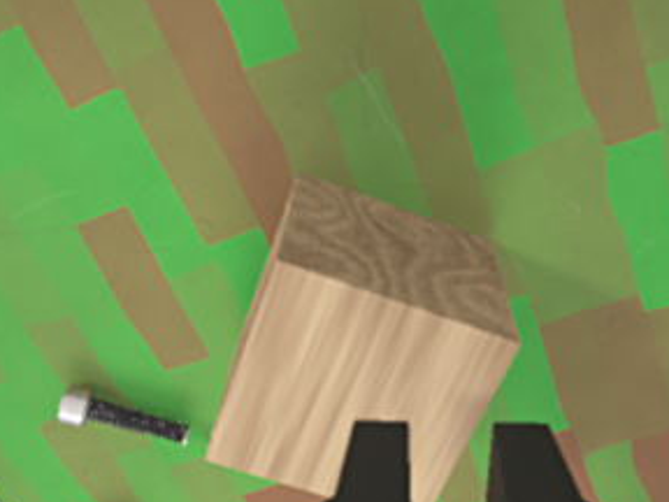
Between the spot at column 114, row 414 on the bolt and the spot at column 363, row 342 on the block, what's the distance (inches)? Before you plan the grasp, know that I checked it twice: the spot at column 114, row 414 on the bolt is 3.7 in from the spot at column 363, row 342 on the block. 3.7
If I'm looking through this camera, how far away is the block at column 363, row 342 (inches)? 6.5
